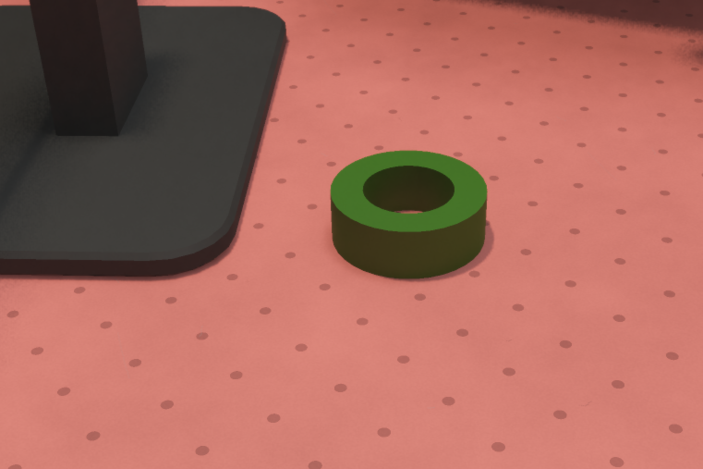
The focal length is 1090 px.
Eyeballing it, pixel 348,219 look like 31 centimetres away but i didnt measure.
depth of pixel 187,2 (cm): 58
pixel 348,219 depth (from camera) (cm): 37
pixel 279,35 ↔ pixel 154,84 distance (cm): 7
